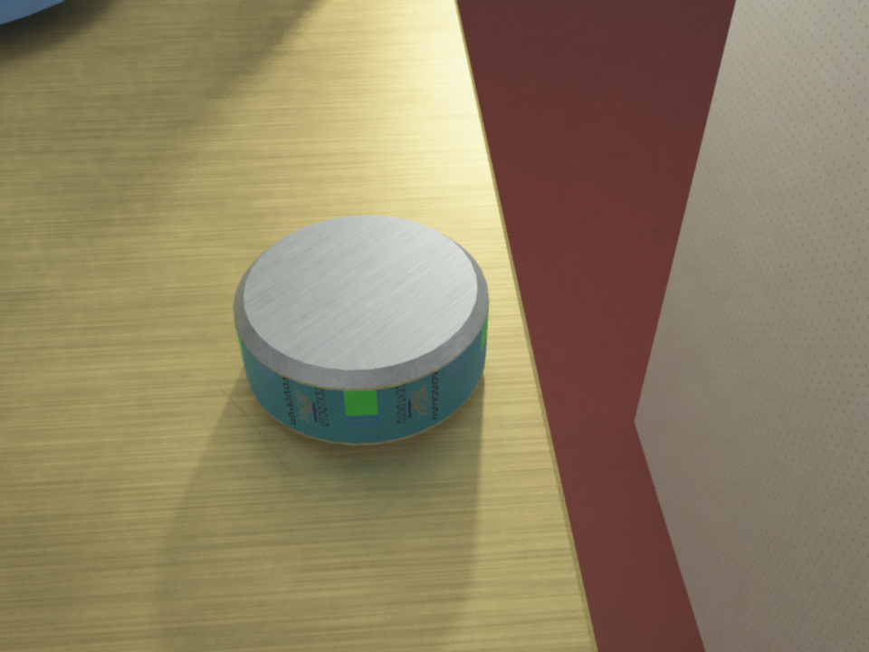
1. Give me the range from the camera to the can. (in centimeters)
27.3 cm.
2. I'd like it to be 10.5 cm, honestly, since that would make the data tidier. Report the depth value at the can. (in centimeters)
27.3 cm.
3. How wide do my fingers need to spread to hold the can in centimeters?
8 cm.
